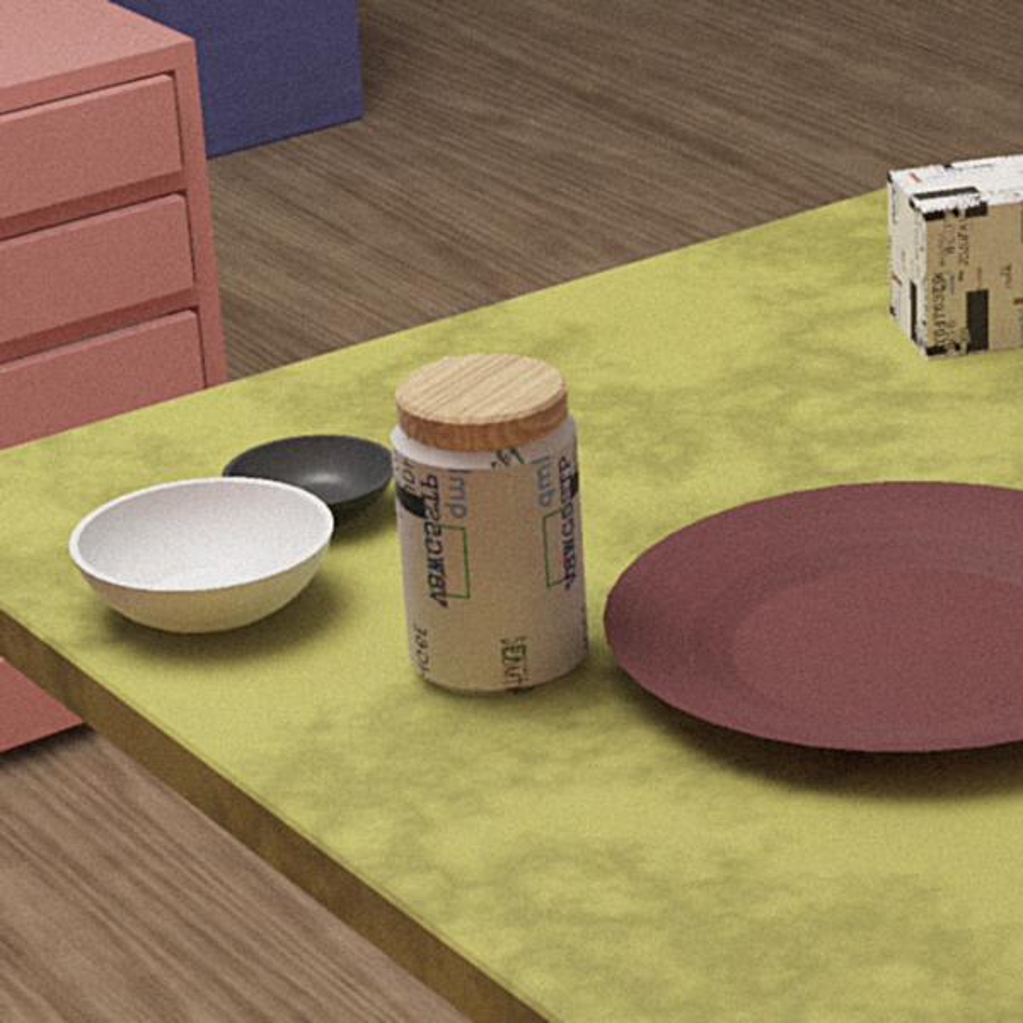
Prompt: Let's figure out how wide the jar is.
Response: 0.07 metres

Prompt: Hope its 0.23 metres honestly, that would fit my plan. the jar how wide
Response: 0.07 metres

